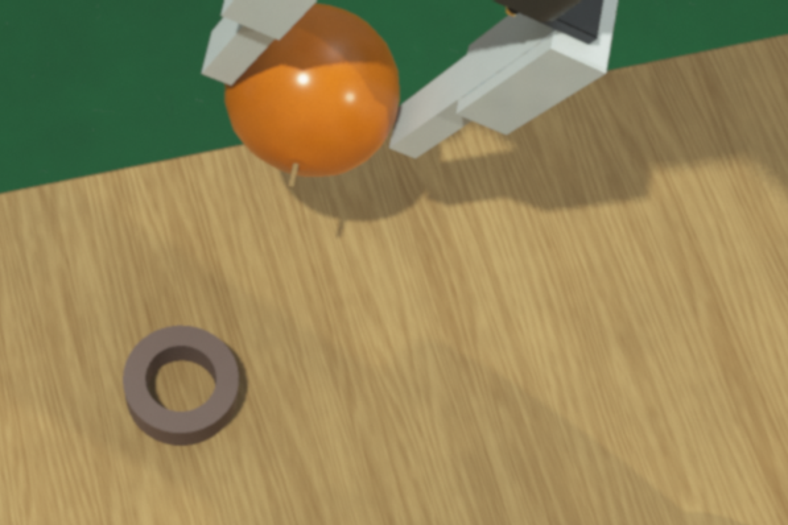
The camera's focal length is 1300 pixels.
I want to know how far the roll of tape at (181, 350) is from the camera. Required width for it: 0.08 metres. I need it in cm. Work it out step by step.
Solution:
Real span ~ 5.1 cm
Edge pixels: (123, 385), (238, 385)
Apparent span = 238 - 123 = 115 px
Distance = focal length * real span / apparent span = 1300 * 5.1 / 115 = 57.7 cm
